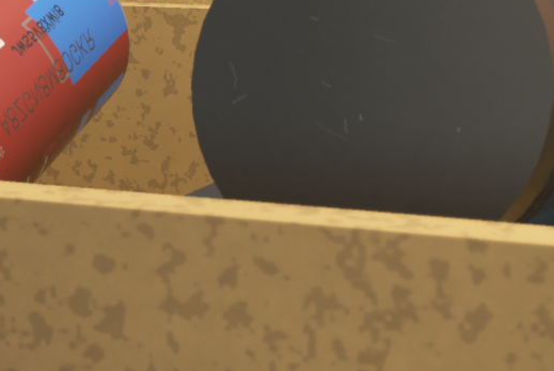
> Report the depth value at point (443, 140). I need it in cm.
31.8 cm.
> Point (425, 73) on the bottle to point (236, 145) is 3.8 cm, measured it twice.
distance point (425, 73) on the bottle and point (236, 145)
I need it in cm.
3.8 cm.
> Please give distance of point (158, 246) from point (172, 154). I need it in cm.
32.4 cm.
